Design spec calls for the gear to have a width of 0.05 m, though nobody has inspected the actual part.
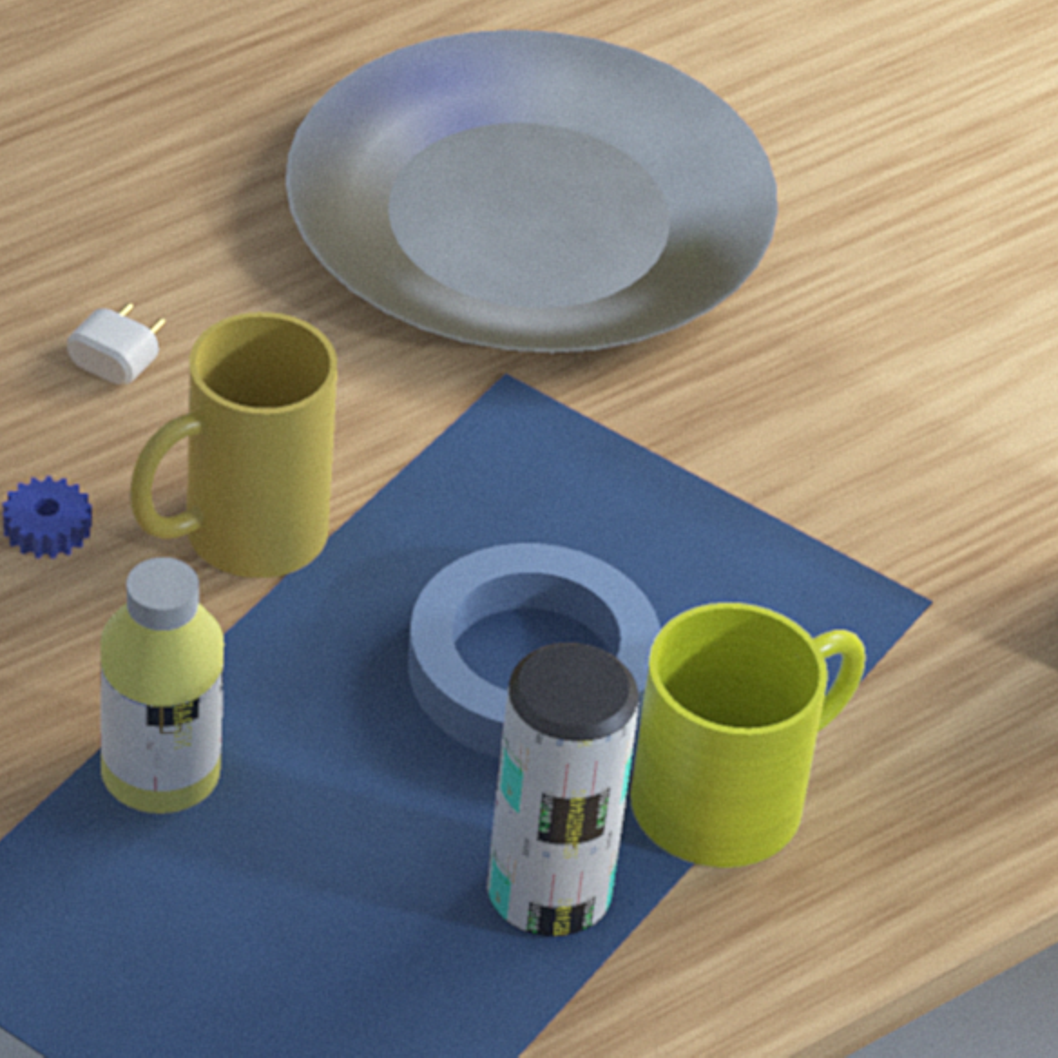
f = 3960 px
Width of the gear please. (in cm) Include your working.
Depth: about 183.6 cm
Edge pixels: (2, 517), (91, 517)
Apparent size = 91 - 2 = 89 px
Physical size = depth * apparent size / focal length = 183.6 * 89 / 3960 = 4.1 cm
